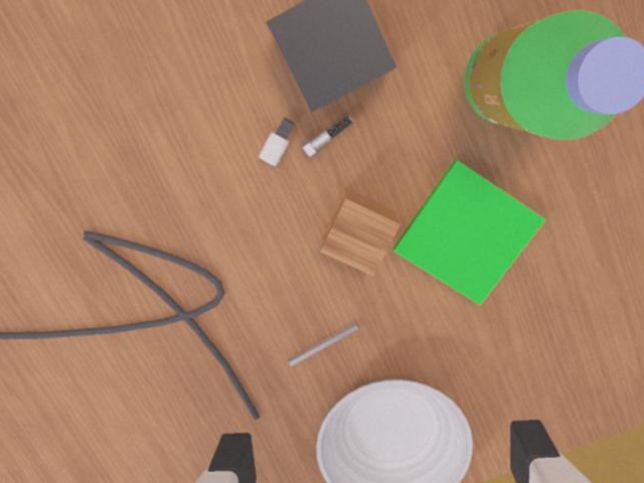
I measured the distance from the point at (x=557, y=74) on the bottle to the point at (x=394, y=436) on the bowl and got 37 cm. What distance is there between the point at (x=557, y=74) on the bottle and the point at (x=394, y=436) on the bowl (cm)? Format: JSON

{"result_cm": 37}

